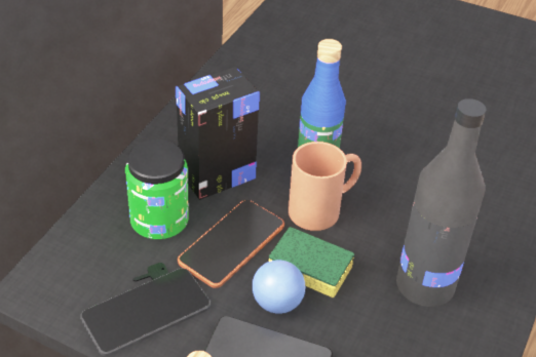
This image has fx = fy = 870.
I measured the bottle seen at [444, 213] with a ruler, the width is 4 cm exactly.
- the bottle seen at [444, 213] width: 4 cm
